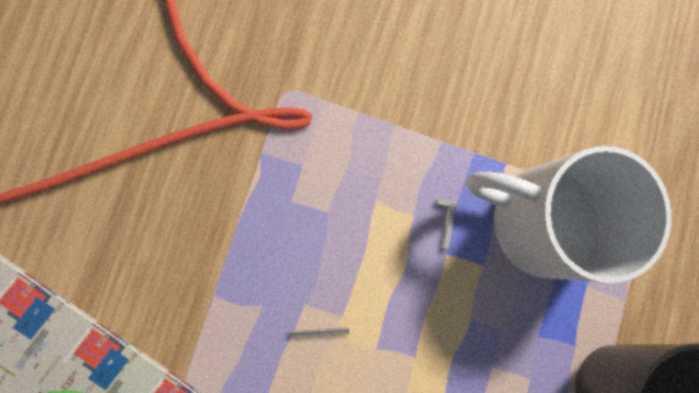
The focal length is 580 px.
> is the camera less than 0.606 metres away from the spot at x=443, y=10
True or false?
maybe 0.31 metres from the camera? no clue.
True
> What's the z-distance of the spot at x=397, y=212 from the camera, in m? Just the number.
0.389
